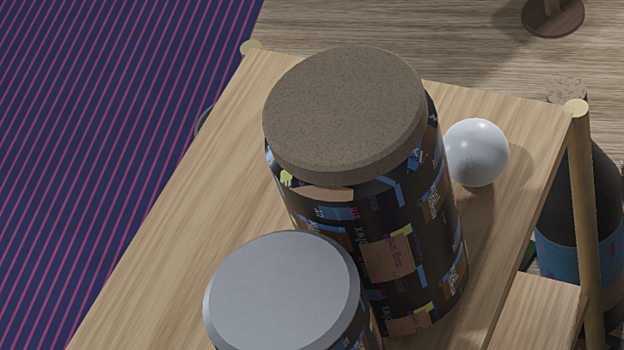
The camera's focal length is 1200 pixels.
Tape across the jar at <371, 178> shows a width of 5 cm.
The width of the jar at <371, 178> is 5 cm.
